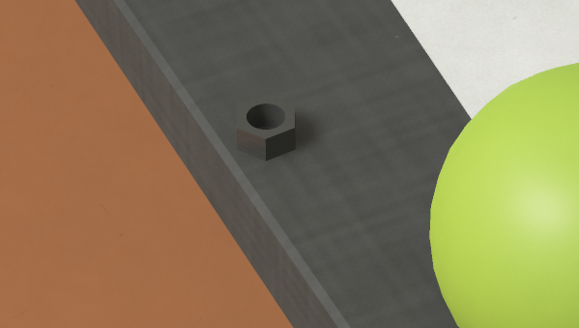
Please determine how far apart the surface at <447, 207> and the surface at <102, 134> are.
140.6 cm

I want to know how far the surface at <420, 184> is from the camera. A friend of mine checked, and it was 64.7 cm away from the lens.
64.7 cm

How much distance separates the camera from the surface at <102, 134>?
195.3 cm

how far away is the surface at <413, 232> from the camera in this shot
63.3 cm

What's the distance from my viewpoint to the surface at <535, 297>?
54.3 cm

